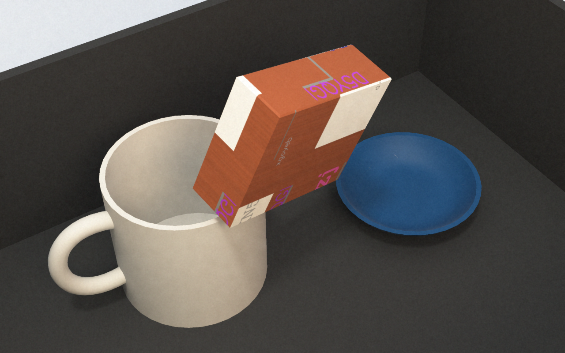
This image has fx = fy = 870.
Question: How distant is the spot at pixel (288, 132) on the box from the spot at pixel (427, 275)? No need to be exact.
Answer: It's about 17 cm.

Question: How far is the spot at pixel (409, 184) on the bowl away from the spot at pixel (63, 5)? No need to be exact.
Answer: 34 cm

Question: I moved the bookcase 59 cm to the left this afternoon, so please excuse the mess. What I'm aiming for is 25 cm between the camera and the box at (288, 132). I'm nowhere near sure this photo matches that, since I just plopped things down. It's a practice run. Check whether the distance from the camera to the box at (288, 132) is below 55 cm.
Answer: yes

